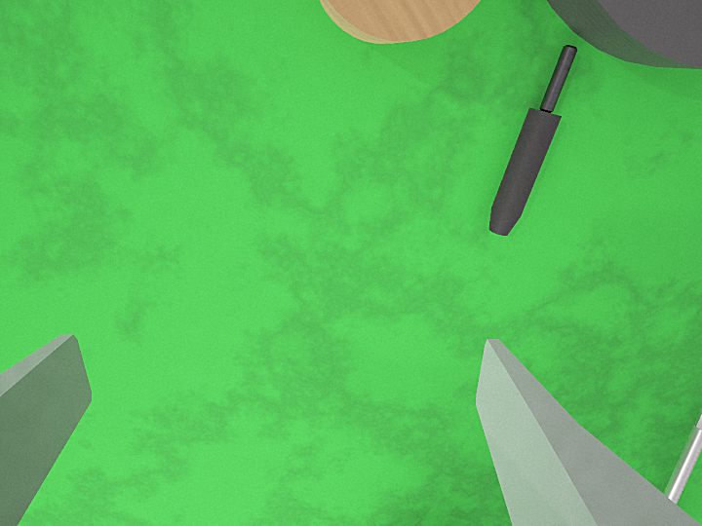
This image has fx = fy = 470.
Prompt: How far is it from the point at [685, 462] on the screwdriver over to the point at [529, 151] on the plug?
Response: 15.3 cm

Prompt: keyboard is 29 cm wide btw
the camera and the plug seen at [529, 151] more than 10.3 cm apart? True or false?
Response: true

